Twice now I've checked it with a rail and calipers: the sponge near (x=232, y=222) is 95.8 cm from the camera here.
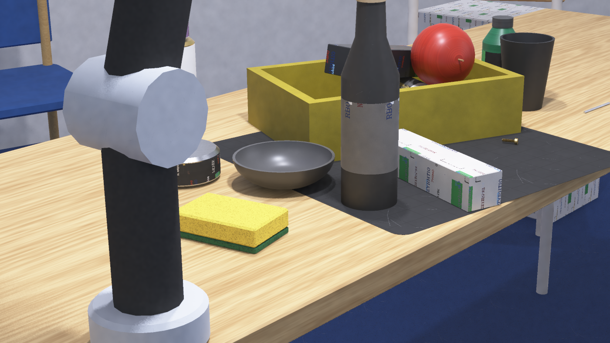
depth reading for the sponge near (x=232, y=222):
95.8 cm.
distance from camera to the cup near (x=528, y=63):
137.4 cm.
